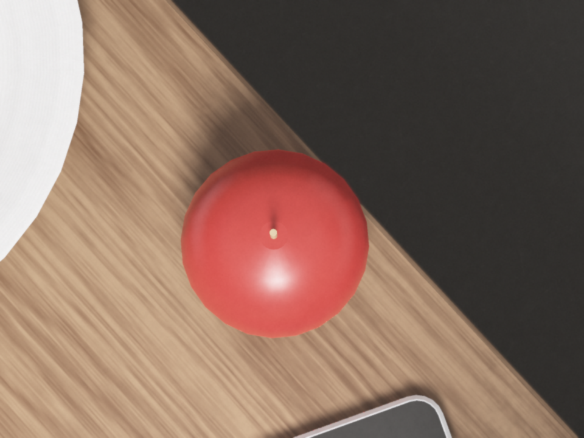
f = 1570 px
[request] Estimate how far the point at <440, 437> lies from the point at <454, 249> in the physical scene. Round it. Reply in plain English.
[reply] Somewhere around 93 centimetres.
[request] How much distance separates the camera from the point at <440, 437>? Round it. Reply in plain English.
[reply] 60 centimetres.
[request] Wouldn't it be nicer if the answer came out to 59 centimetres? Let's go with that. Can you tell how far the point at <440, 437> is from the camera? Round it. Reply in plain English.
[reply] I'd estimate 60 centimetres.
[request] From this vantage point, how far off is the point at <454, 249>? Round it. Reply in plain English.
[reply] I'd say 153 centimetres.
